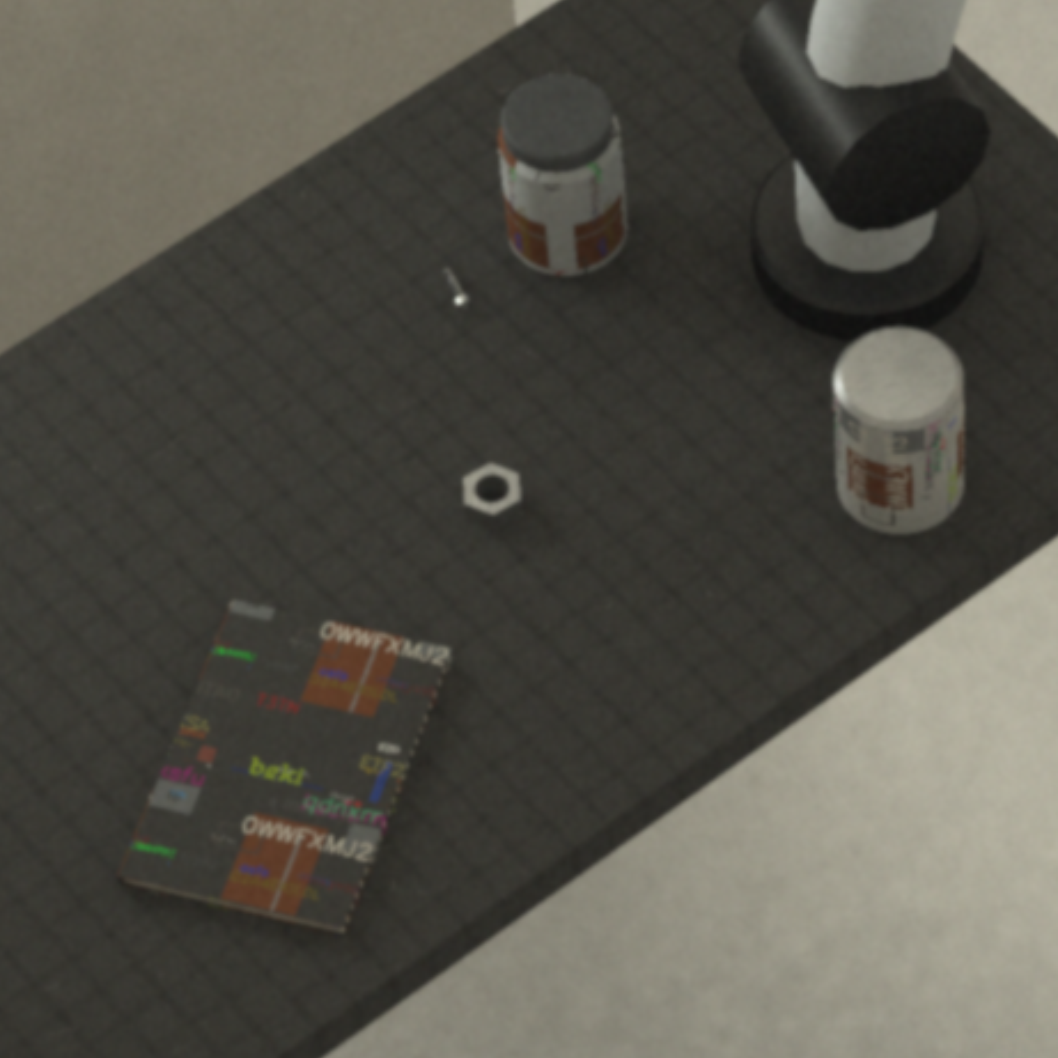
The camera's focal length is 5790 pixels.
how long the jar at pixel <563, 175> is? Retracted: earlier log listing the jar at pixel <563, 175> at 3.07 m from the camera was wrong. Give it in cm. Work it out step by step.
Distance ≈ 345.5 cm
Endpoints: (552, 77), (573, 273)
Size in the image = √((573 - 552)² + (273 - 77)²) = 197 px
True size = distance × size in the image / focal length = 345.5 × 197 / 5790 = 11.8 cm
